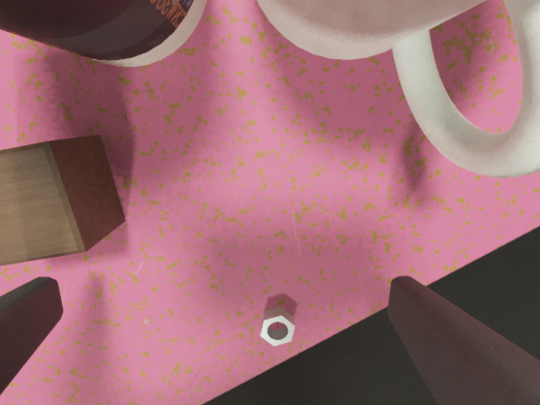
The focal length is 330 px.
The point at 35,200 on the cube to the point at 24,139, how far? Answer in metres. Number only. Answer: 0.044
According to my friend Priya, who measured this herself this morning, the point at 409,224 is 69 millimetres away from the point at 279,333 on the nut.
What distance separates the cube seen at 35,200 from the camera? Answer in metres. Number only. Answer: 0.092
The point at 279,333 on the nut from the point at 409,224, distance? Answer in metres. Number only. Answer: 0.069
